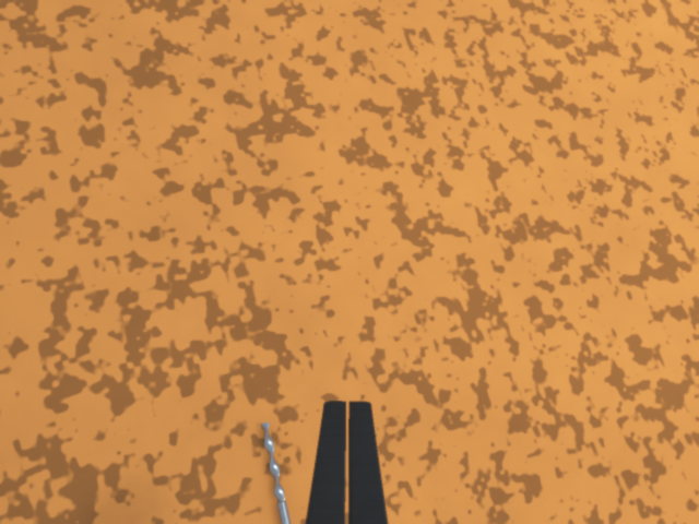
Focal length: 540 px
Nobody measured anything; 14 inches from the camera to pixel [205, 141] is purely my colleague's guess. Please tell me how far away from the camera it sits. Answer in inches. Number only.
12.2
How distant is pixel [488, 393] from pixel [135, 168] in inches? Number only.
9
